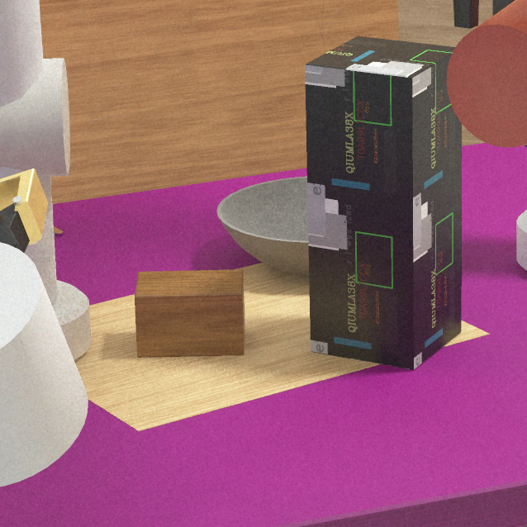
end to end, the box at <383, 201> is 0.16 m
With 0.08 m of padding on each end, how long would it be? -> 0.32 m.
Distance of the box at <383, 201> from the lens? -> 1.29 m.
